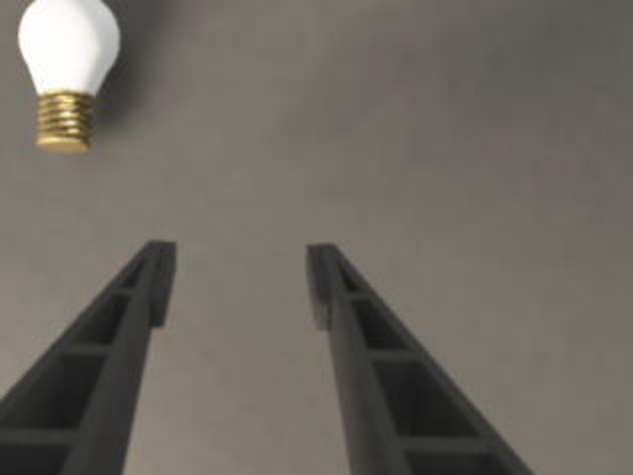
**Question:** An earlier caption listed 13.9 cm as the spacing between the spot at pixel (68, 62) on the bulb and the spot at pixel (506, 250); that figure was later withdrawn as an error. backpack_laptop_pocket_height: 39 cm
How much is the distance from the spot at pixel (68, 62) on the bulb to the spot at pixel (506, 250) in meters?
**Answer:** Looks like 0.106 meters.

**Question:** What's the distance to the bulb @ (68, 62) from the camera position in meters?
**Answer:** Approximately 0.142 meters.

